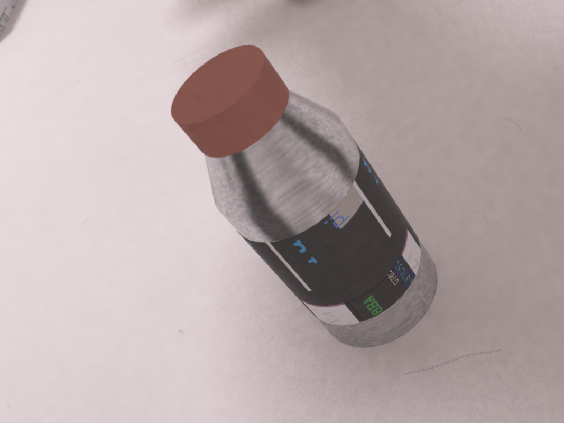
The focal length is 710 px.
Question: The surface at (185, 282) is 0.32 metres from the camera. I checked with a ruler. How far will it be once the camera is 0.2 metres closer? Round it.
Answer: 0.12 metres

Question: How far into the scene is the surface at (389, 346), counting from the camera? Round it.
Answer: ~0.24 metres

